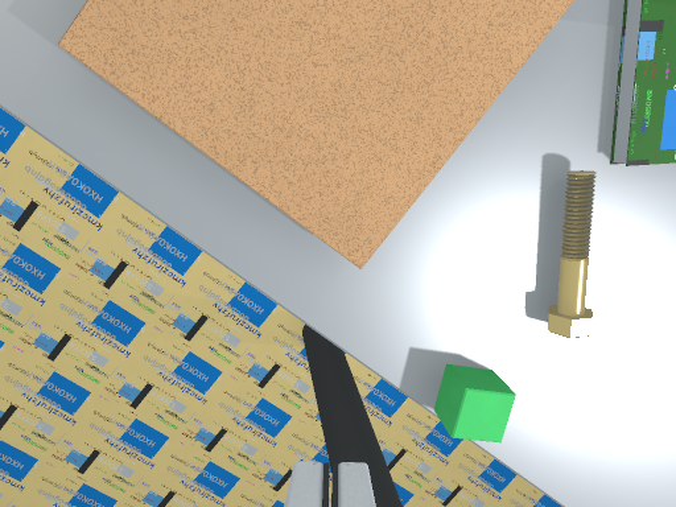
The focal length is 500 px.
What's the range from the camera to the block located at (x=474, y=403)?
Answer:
approx. 36cm
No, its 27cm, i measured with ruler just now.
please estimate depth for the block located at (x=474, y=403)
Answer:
27cm
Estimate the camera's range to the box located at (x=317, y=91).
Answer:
approx. 22cm
